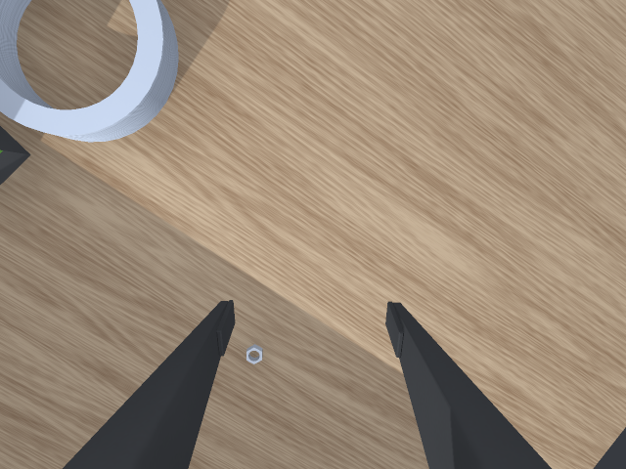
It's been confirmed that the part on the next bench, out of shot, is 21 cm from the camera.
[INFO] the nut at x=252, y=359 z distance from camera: 21.9 cm
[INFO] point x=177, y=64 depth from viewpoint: 19.9 cm
